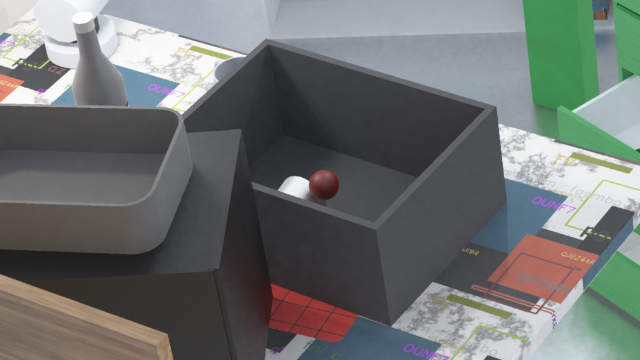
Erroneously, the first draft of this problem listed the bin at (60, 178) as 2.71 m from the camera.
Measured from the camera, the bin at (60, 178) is 3.27 m away.
